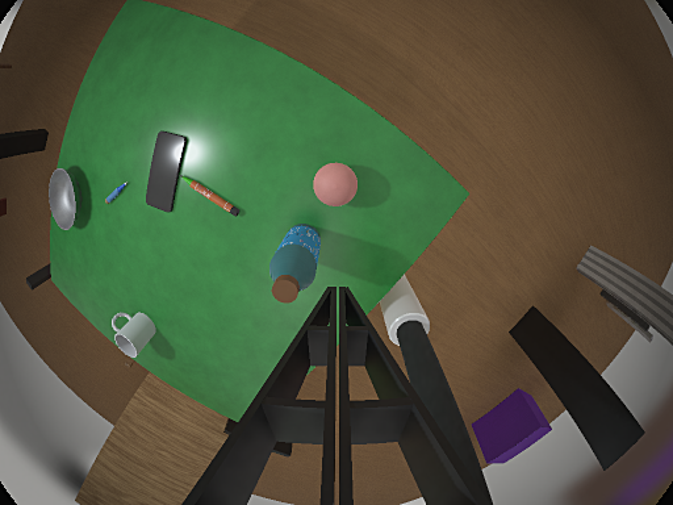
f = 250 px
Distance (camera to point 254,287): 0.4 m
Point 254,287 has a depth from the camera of 0.4 m.
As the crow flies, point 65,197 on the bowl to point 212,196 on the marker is 0.428 m.
